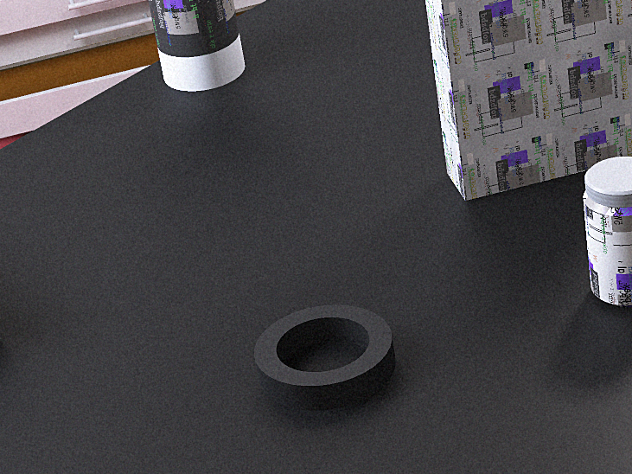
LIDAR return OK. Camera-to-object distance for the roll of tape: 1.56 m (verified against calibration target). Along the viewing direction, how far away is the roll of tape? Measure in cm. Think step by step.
Distance ≈ 156.0 cm, as given
Answer: 156.0 cm
